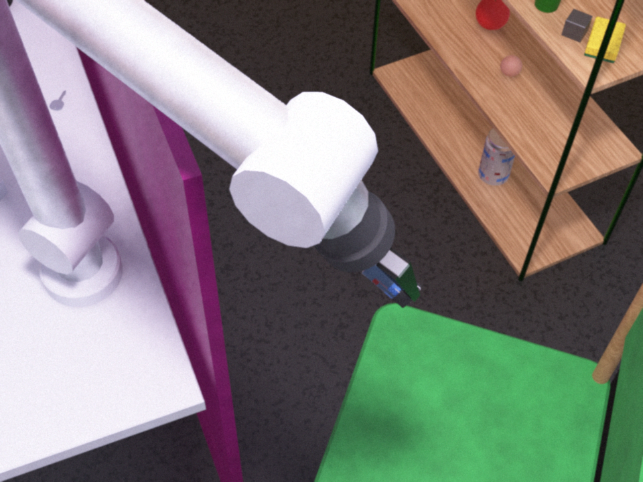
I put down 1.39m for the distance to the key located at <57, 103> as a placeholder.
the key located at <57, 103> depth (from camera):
1.7m
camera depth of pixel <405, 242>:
2.31m
